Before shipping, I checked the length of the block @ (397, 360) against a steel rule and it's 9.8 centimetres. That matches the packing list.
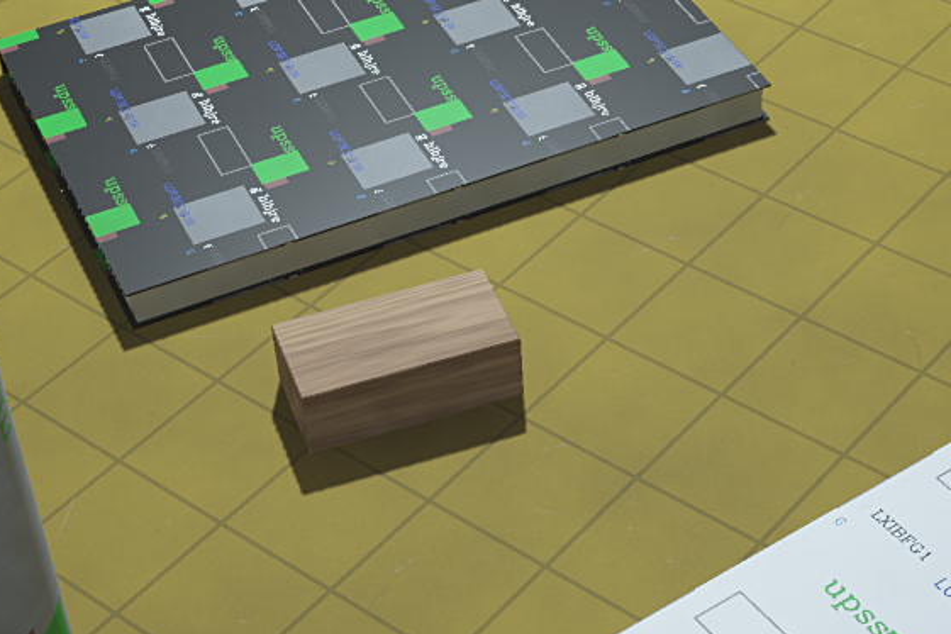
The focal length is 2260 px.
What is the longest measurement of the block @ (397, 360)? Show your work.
Actual size ≈ 9.8 cm (as stated)
So the length is 9.8 cm.
